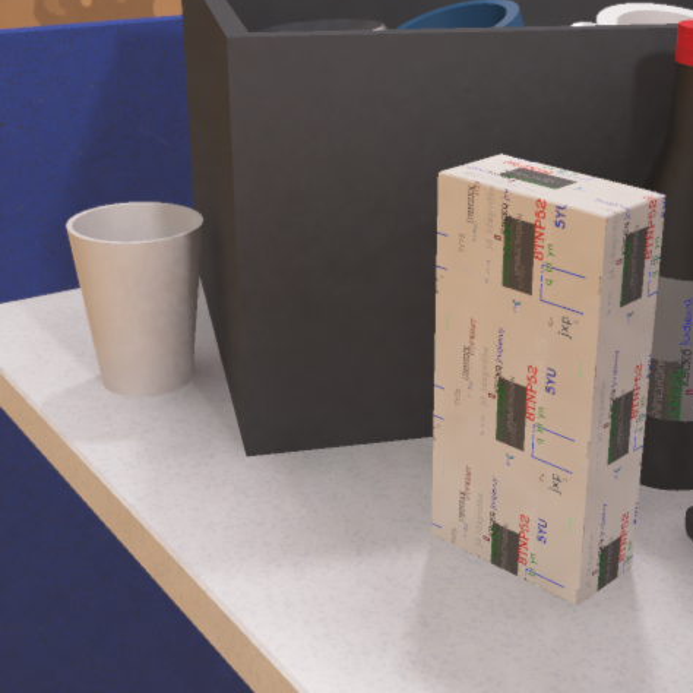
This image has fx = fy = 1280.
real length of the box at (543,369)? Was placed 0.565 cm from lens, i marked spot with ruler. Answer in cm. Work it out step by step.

0.565 cm can't be right, so I'll go by the picture.
Distance: about 56.5 cm
Opposite edges: (516, 575), (554, 168)
Size in the image = sqrt((554 - 516)^2 + (575 - 168)^2) = 409 px
Real size = distance * size in the image / focal length = 56.5 * 409 / 1280 = 18.1 cm
